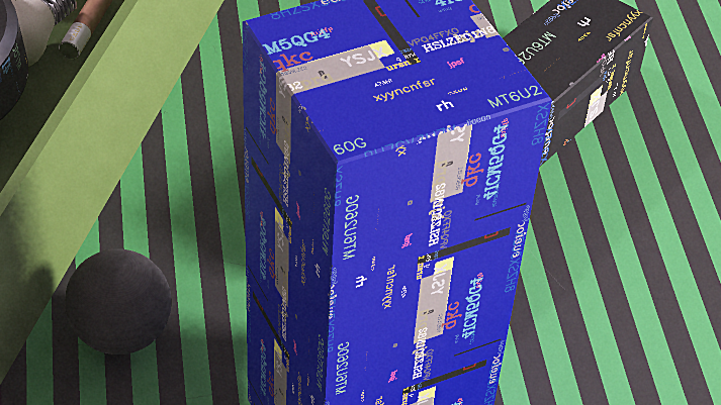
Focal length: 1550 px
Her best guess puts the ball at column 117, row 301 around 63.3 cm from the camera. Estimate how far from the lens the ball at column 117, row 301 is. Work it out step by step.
Actual span ~ 4.1 cm
Endpoints: (65, 301), (170, 301)
Span in the image = 170 - 65 = 105 px
Distance from the camera = focal length * actual span / span in the image = 1550 * 4.1 / 105 = 60.5 cm
